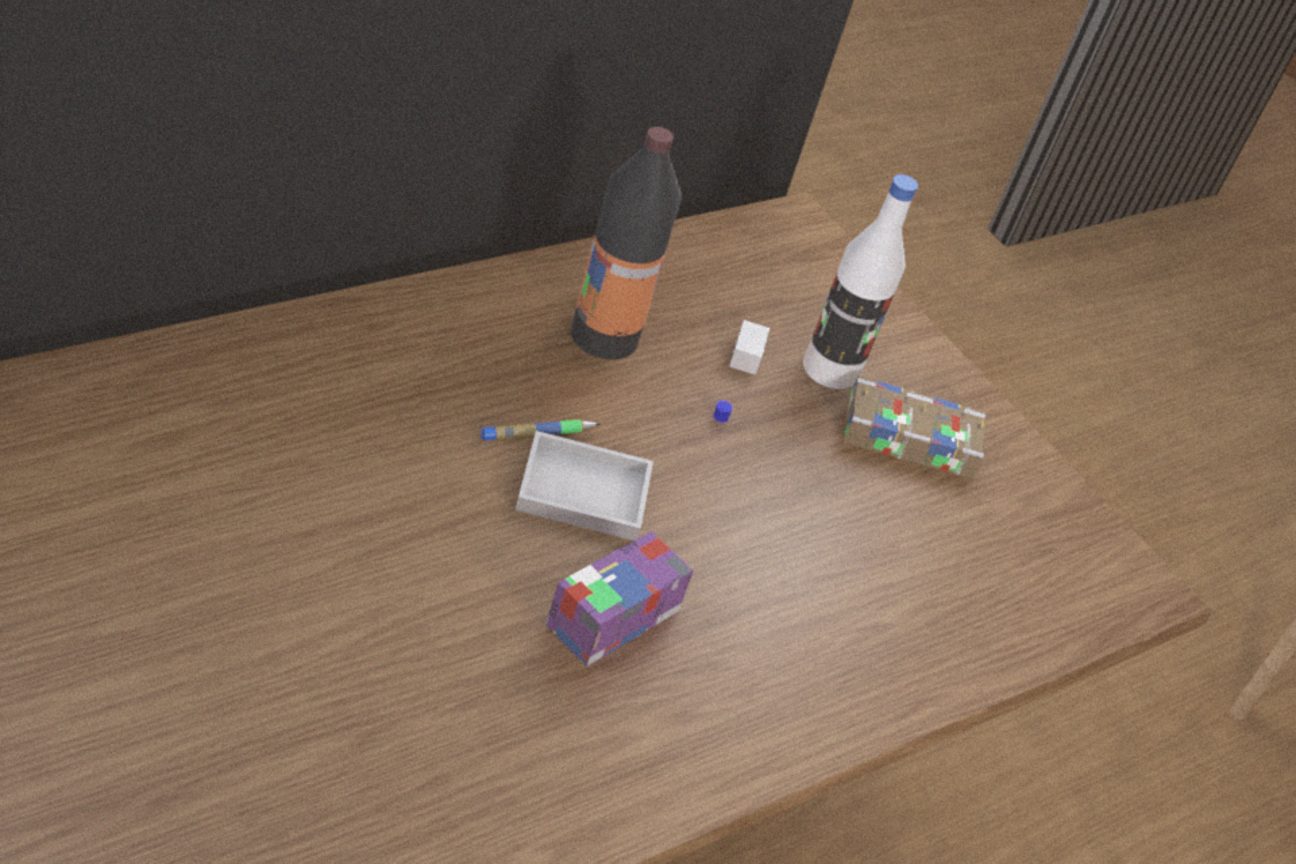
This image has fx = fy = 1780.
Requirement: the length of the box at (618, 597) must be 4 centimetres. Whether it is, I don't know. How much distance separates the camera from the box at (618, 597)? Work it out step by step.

Actual span ≈ 15.6 cm
Edge pixels: (556, 634), (681, 559)
Span in the image = √((681 − 556)² + (634 − 559)²) = 146 px
Distance from the camera = focal length × actual span ÷ span in the image = 1780 × 15.6 ÷ 146 = 190.2 cm
